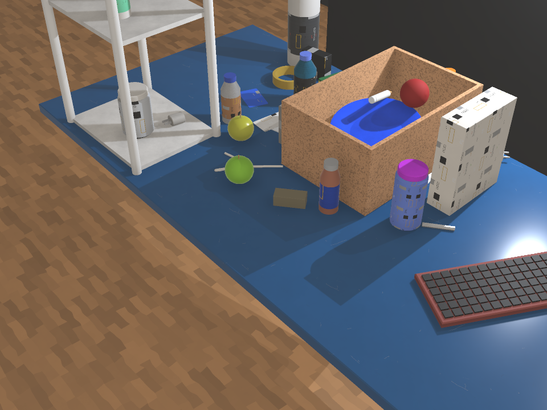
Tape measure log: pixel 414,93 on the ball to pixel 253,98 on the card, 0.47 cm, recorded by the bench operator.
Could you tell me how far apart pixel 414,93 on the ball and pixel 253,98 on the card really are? That 0.47 cm doesn't fit this picture. I'd estimate 0.47 m.
